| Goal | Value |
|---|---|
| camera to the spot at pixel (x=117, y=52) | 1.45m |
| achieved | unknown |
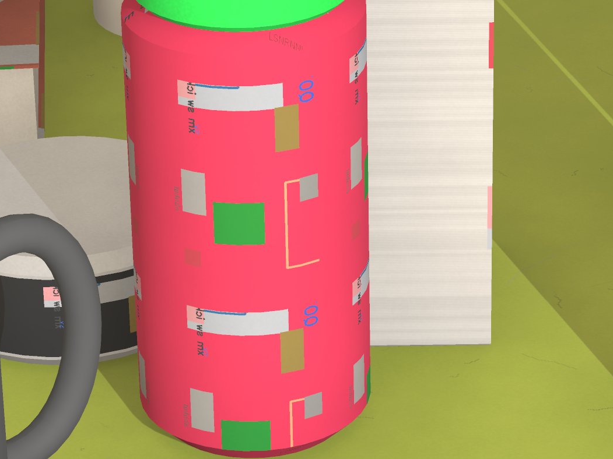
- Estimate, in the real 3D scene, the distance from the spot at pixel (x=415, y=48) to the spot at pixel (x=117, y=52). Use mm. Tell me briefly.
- Somewhere around 246 millimetres.
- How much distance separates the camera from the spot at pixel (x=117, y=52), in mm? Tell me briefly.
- 1113 millimetres from the camera.
